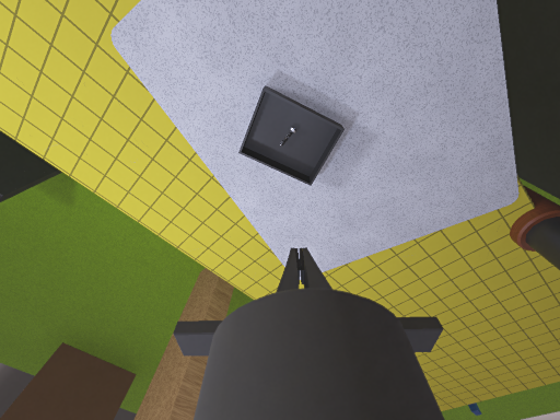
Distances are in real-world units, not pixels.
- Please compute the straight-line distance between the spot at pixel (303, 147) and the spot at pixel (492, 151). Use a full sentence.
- The segment joining the spot at pixel (303, 147) and the spot at pixel (492, 151) has a length of 0.29 metres.
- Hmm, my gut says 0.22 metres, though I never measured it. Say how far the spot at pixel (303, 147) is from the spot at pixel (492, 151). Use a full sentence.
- The 3D distance between the spot at pixel (303, 147) and the spot at pixel (492, 151) comes to 0.29 metres.
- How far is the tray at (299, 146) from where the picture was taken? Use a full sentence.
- In camera coordinates, the tray at (299, 146) has a depth of 0.39 metres.
